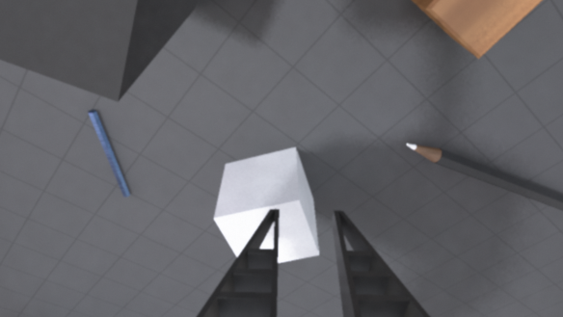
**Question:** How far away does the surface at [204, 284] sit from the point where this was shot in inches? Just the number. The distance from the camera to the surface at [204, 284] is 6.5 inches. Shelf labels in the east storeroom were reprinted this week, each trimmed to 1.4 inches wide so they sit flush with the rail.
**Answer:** 6.5

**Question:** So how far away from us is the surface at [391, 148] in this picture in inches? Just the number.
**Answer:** 4.6

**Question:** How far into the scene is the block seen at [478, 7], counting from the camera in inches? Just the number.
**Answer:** 2.8

